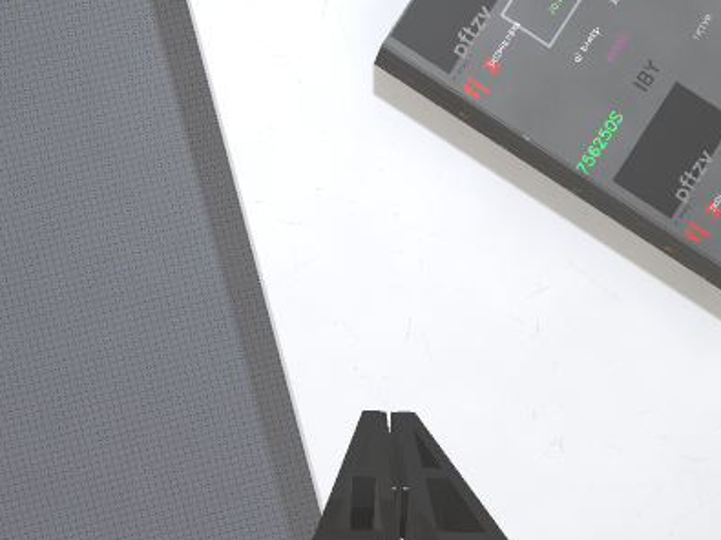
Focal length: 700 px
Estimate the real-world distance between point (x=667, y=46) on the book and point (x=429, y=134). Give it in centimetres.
10.4 centimetres.

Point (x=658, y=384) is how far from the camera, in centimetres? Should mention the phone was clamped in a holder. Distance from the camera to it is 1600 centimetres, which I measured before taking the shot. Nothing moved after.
I think there's been a mix-up: it looks like 33.7 centimetres, not 1600 centimetres.

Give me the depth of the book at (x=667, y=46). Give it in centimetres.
29.3 centimetres.

